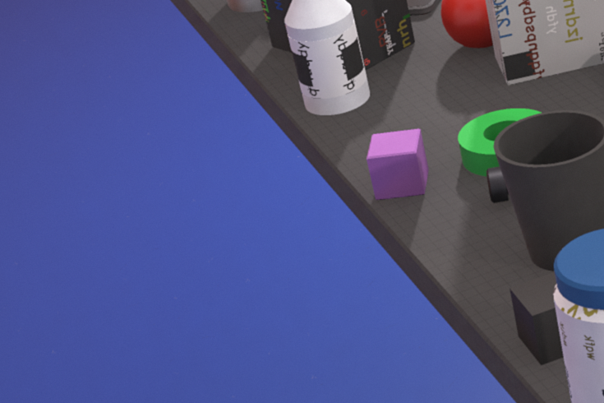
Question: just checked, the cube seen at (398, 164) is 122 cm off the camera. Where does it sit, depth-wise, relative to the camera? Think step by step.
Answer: Depth ≈ 122.0 cm, as given
So the depth is 122.0 cm.
